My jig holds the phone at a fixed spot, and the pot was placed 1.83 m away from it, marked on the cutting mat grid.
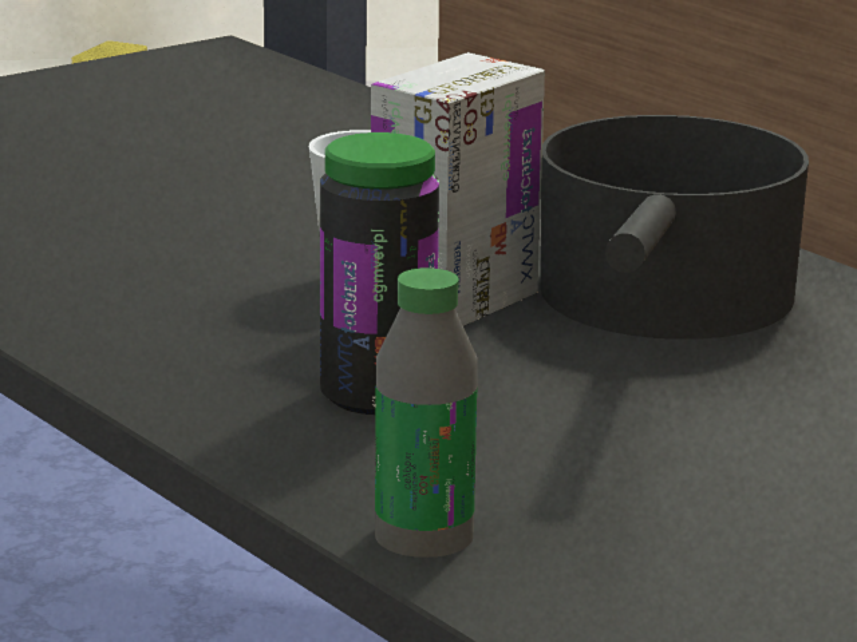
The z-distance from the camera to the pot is 1.83 m.
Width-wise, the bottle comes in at 0.06 m.
